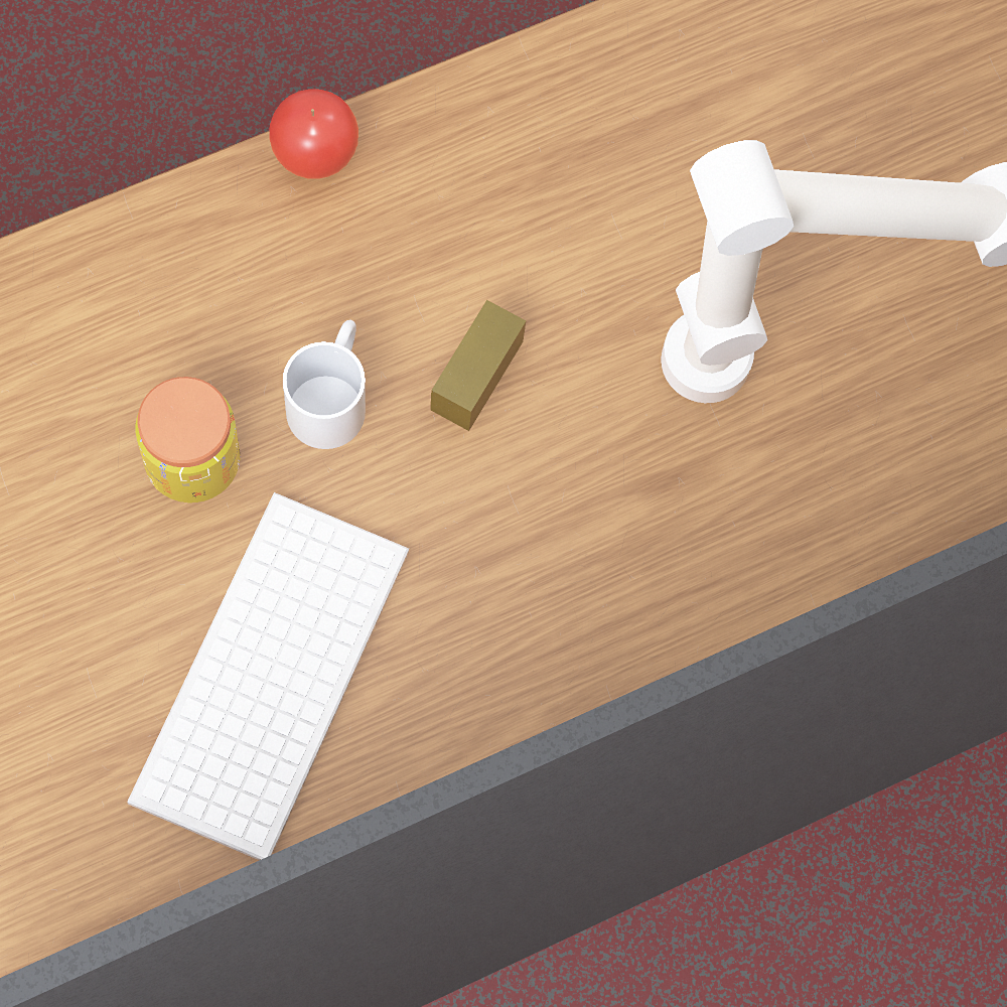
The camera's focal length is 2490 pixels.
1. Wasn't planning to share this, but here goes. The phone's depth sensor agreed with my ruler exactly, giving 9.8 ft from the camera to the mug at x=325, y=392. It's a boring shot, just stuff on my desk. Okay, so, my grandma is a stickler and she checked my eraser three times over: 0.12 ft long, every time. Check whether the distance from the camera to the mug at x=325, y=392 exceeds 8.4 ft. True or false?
True
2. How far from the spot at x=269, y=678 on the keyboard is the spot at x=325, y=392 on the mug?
1.2 ft
